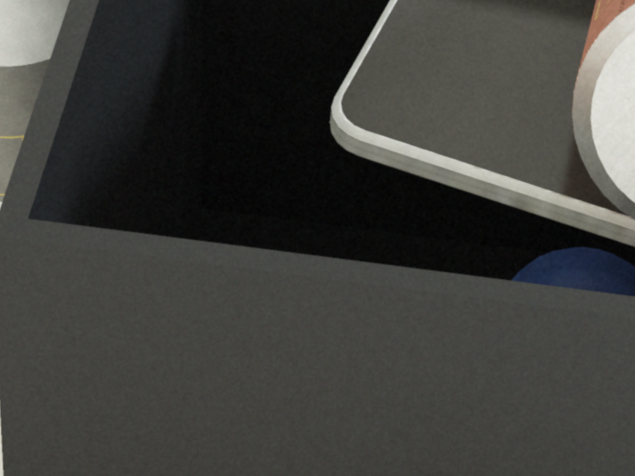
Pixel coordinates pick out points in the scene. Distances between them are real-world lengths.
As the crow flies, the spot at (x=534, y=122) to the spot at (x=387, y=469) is 11.4 centimeters.
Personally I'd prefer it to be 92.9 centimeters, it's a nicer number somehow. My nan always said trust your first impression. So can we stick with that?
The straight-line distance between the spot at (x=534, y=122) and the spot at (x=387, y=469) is 11.4 centimeters.
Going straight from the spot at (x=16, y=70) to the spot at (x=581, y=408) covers 24.9 centimeters.
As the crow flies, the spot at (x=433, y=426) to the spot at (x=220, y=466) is 4.8 centimeters.
